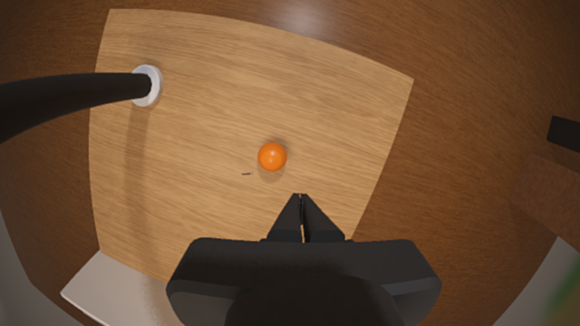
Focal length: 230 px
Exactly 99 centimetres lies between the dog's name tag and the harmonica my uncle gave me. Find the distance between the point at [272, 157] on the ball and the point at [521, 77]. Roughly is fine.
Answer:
220 centimetres
